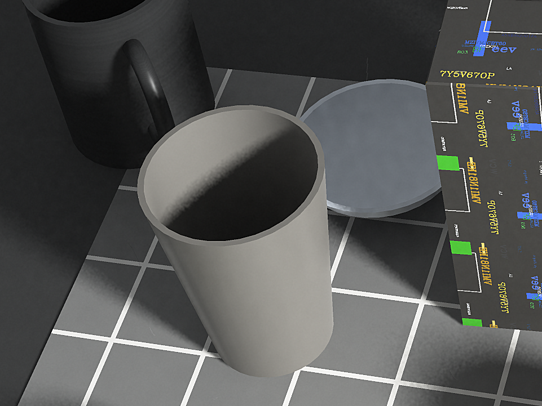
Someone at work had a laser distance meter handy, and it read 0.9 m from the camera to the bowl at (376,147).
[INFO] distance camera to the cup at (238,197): 0.82 m
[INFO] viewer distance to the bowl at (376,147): 0.9 m
